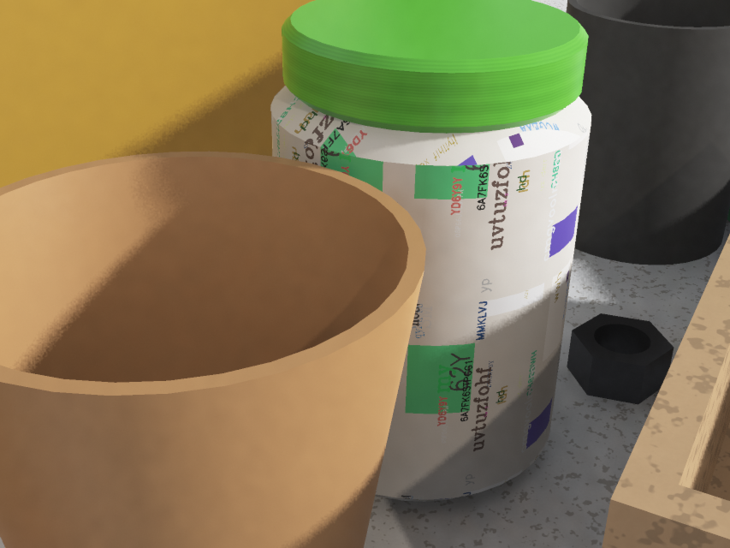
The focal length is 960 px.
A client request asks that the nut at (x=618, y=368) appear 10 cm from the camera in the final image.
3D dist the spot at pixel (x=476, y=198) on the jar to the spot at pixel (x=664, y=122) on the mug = 16 cm
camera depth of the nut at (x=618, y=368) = 27 cm
